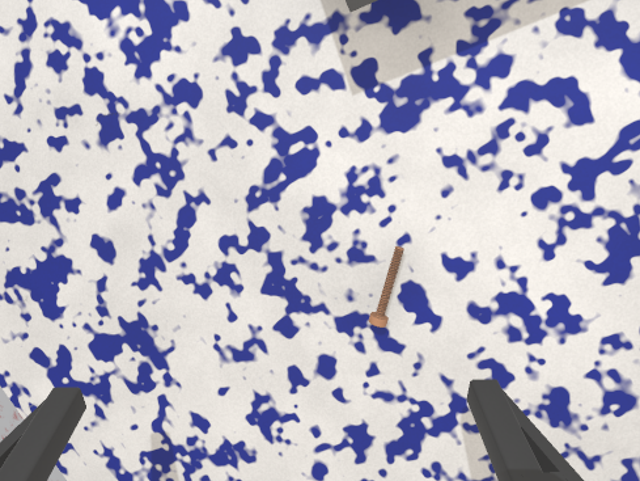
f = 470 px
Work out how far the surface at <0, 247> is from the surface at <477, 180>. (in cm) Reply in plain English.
The distance from the surface at <0, 247> to the surface at <477, 180> is 16.7cm.

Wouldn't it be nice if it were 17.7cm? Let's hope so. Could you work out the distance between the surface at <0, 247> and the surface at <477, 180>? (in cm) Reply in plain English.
From the surface at <0, 247> to the surface at <477, 180> it is 16.7cm.

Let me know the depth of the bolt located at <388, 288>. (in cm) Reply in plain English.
The range from the camera to the bolt located at <388, 288> is 14.1cm.

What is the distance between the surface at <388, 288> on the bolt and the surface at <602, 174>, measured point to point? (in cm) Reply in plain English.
The segment joining the surface at <388, 288> on the bolt and the surface at <602, 174> has a length of 6.7cm.

